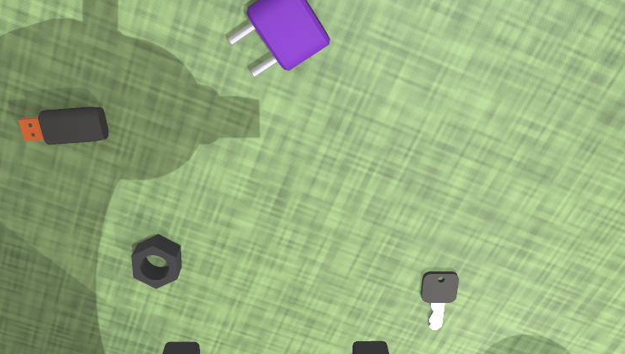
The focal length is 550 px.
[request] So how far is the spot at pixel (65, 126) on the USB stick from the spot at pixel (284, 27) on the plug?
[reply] 4.9in
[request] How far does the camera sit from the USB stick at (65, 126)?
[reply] 11in
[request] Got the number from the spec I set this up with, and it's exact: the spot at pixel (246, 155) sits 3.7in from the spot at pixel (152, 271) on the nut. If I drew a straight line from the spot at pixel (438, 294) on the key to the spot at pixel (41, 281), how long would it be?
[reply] 9.7in
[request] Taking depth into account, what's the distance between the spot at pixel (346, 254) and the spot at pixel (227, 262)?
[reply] 2.9in
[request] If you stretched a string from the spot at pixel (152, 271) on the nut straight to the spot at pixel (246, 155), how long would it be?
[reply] 3.7in
